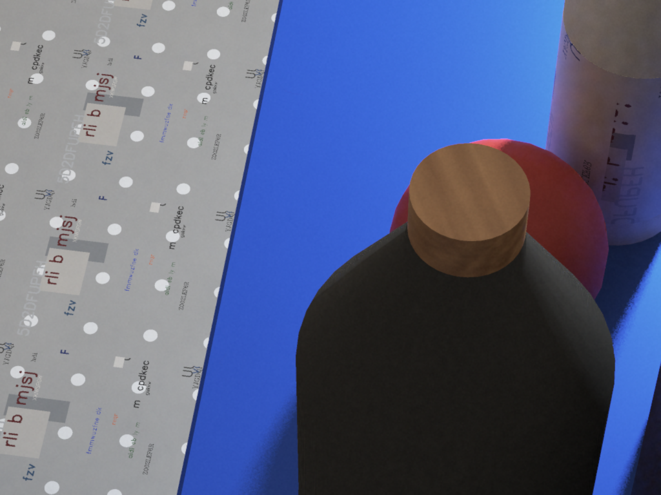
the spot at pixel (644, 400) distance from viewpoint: 899 mm
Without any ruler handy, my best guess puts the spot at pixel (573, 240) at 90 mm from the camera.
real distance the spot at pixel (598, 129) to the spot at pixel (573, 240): 49 mm
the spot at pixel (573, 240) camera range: 860 mm
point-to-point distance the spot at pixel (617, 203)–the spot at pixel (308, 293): 128 mm
